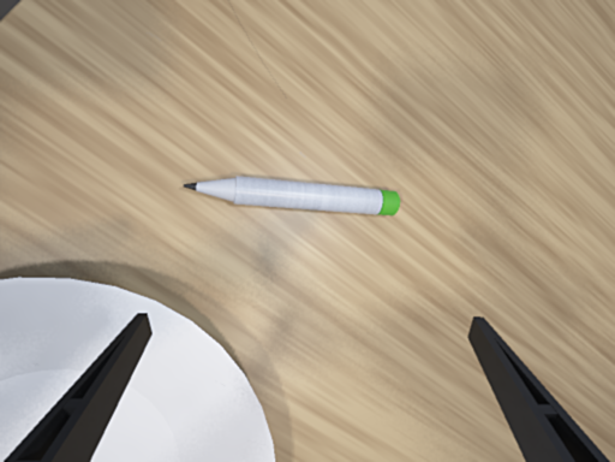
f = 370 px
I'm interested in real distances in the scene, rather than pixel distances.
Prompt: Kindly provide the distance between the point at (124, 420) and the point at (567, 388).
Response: 26.8 cm

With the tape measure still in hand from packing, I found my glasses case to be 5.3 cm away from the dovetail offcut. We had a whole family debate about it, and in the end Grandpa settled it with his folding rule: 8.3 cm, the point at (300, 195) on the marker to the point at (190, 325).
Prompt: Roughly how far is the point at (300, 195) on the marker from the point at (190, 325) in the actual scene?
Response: 8.3 cm

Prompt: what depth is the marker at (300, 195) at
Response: 19.3 cm

